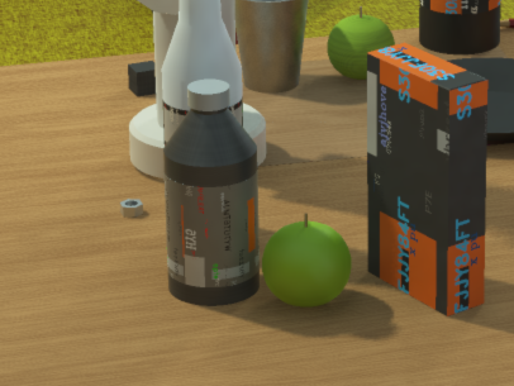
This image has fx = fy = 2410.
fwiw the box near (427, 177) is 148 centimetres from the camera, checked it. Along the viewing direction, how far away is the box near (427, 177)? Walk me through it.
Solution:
Distance = 148.0 cm (your figure)
No estimate is needed, so the answer is 148.0 cm.
